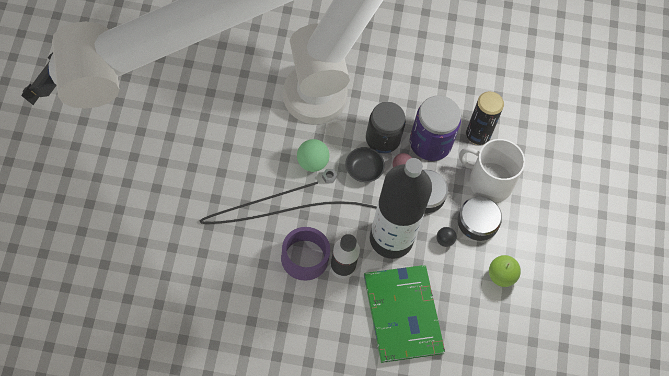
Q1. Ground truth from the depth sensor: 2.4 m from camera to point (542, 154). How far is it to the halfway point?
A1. 1.2 m

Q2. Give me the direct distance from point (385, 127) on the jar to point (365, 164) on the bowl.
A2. 0.1 m

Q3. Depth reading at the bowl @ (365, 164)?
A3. 2.35 m

